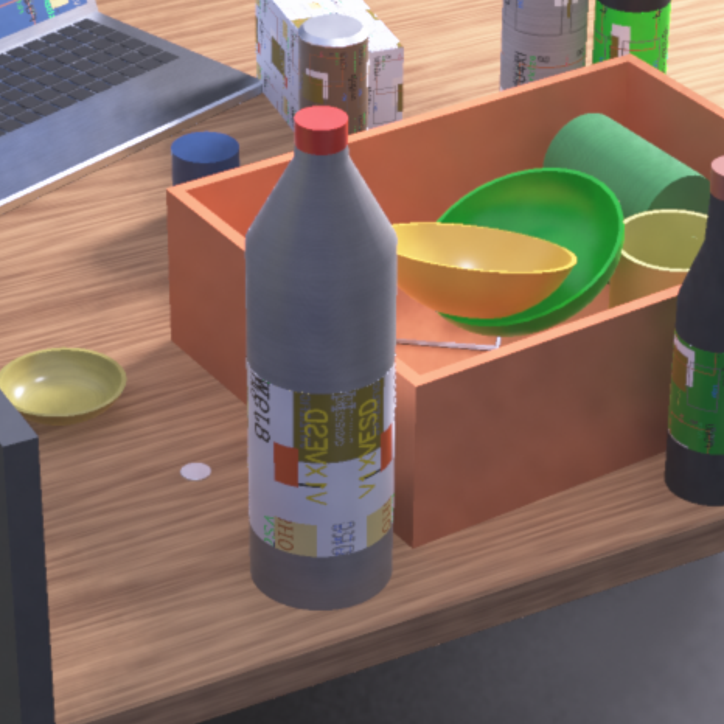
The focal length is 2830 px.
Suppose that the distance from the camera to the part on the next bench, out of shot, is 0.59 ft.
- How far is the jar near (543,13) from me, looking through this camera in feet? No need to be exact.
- About 7 ft
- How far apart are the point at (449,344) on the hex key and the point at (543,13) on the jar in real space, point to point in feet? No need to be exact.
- About 1 ft
